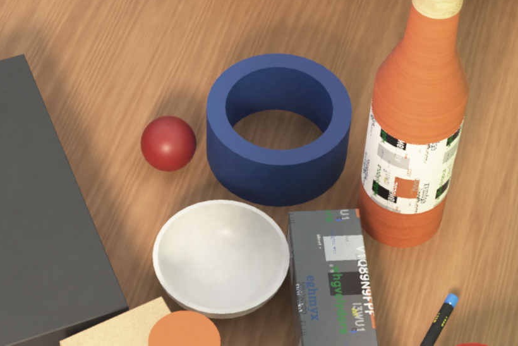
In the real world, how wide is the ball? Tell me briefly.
39 millimetres wide.
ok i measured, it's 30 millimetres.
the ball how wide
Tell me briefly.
30 millimetres wide.
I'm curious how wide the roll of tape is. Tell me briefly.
76 millimetres wide.
